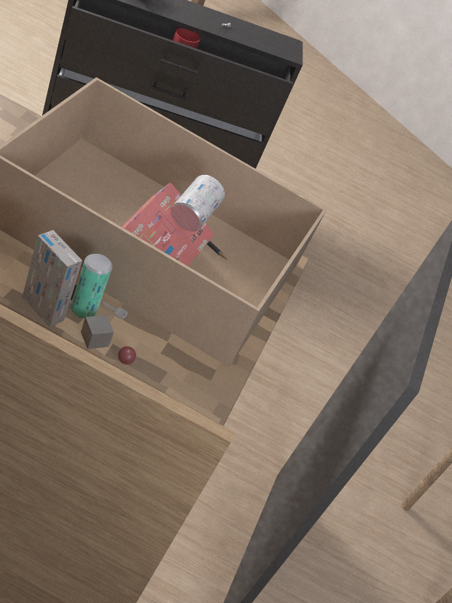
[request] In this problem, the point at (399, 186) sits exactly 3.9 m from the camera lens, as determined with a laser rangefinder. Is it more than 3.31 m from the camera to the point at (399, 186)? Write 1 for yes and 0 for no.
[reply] 1
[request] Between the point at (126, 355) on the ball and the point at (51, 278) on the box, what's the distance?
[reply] 0.2 m
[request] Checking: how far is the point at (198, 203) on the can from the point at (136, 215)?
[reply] 0.13 m
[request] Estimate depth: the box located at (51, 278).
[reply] 1.61 m
